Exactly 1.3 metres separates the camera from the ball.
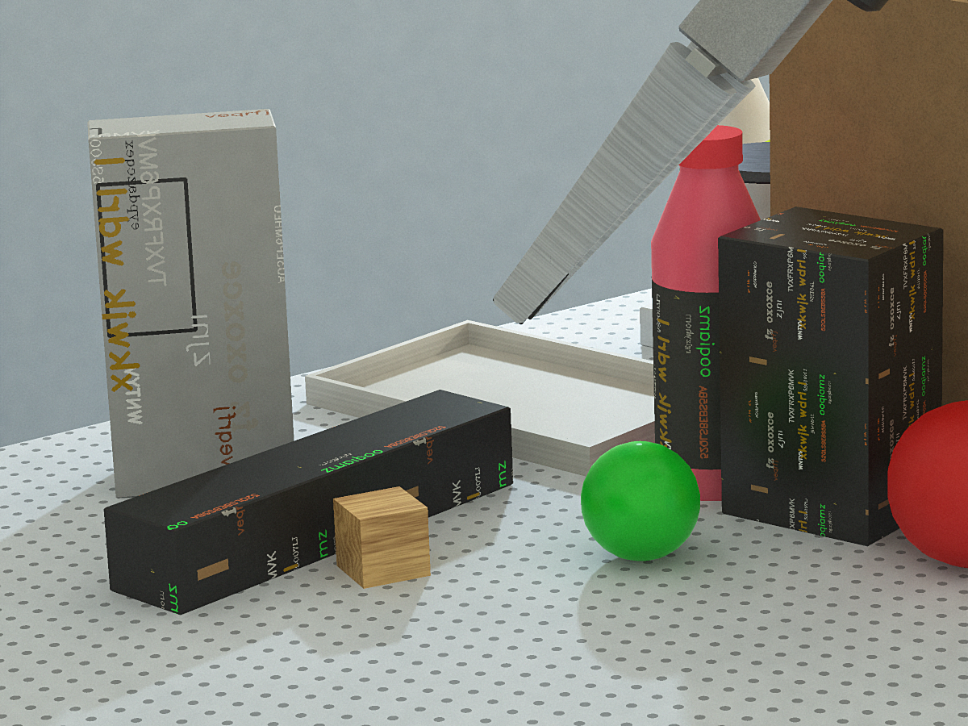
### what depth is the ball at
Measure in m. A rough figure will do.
1.3 metres.

